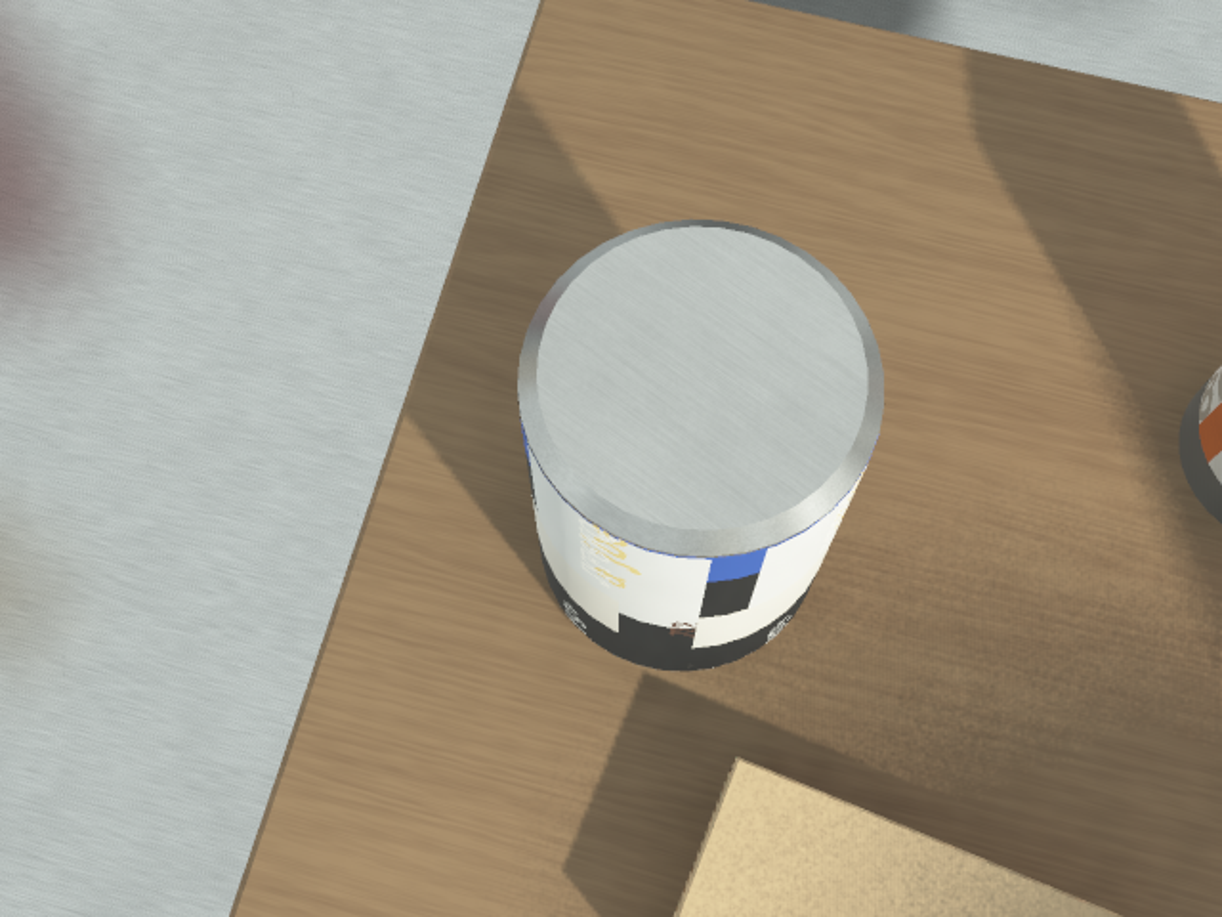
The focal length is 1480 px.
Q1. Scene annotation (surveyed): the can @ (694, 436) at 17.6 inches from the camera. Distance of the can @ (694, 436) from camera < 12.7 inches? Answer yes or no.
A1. No.

